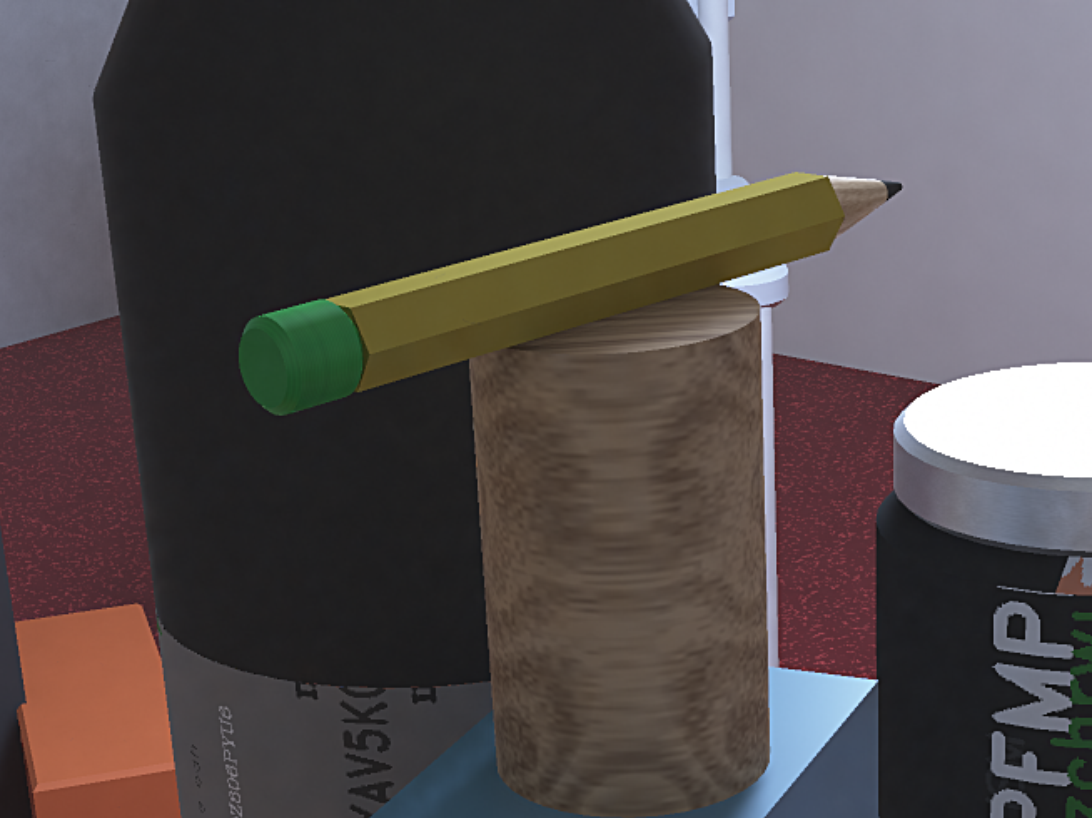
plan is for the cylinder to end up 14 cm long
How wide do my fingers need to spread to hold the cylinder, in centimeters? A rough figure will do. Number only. 3
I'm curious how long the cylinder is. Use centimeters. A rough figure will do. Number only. 6
